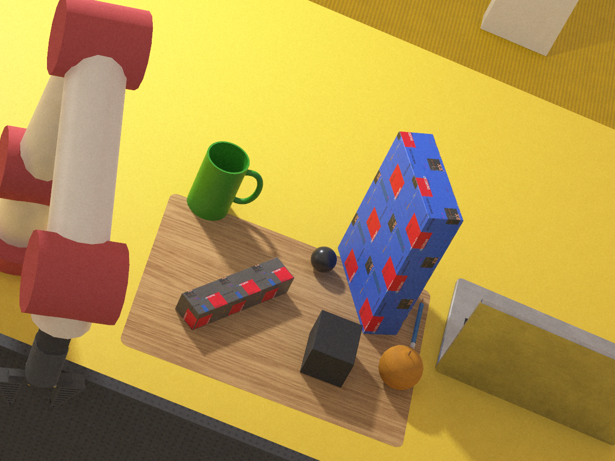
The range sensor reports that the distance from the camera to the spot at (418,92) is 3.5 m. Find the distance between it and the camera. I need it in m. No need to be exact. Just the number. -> 3.5
